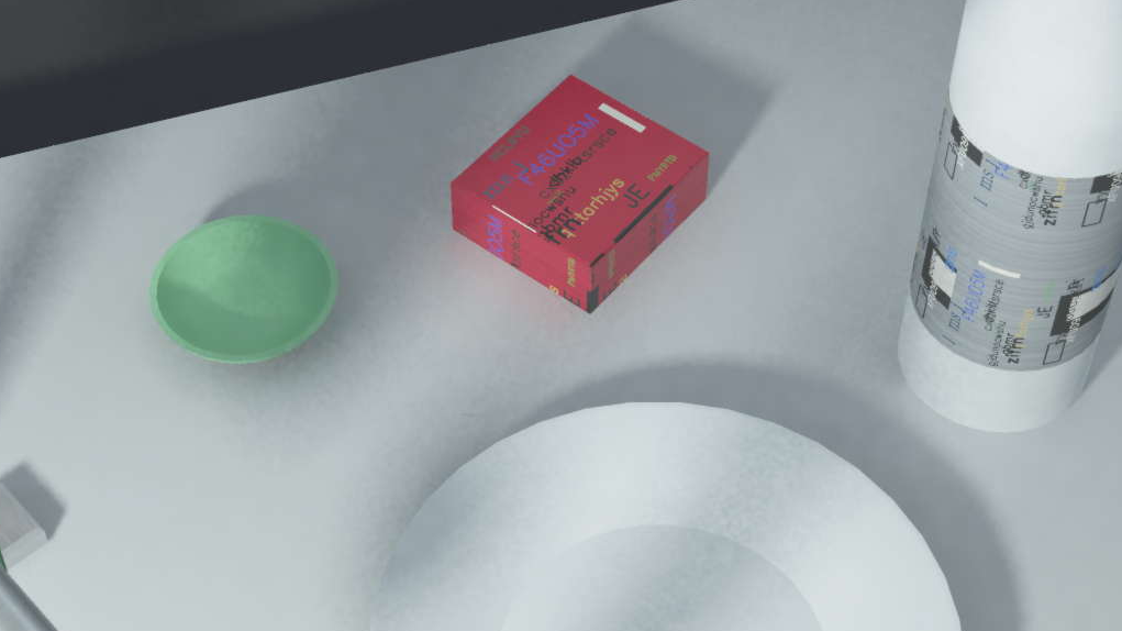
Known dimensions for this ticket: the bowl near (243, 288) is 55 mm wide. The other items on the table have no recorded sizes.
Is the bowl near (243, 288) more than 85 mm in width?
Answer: nope
